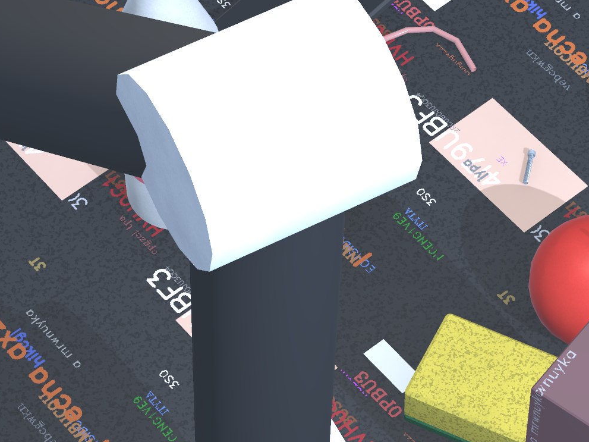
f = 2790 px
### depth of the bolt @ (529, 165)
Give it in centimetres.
Somewhere near 162 cm.

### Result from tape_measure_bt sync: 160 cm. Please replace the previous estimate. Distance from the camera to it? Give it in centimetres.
160 cm from the camera.

